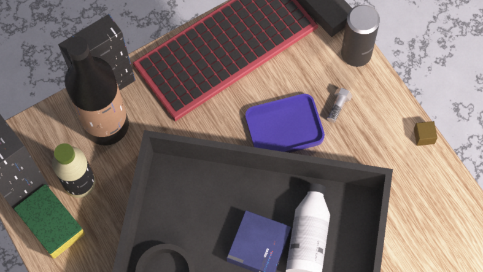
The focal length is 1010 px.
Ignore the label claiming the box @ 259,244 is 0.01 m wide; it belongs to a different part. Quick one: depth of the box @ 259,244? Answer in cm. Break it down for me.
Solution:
Actual size: about 7.7 cm
Endpoints: (235, 235), (281, 252)
Size in the image = sqrt((281 - 235)^2 + (252 - 235)^2) = 49 px
Distance from the camera = focal length * actual size / size in the image = 1010 * 7.7 / 49 = 158.7 cm
